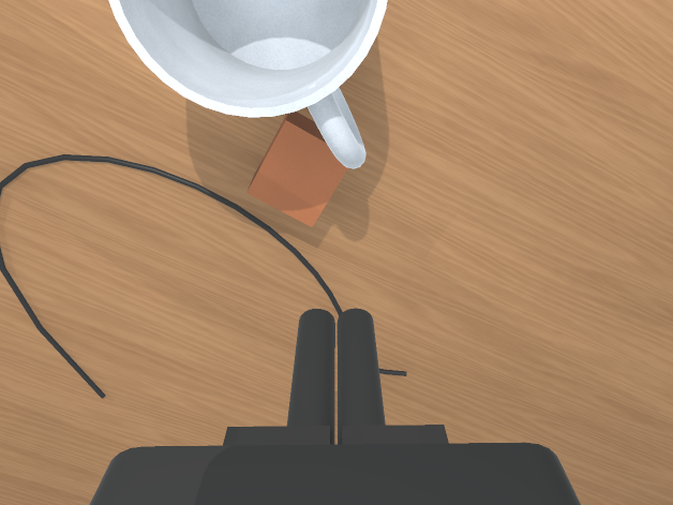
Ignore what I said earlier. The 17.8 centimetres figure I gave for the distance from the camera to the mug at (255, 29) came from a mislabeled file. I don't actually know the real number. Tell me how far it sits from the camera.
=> 24.7 centimetres.
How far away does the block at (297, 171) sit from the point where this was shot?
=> 25.2 centimetres.
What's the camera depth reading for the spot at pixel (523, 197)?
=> 28.9 centimetres.
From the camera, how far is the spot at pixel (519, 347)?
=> 33.3 centimetres.
